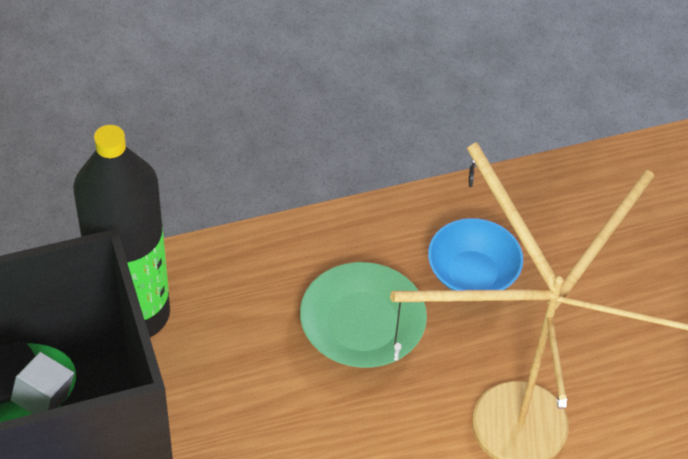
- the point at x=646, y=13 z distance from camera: 2.99 metres
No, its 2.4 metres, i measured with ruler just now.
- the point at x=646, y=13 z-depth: 2.4 metres
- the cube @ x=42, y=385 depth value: 1.17 metres
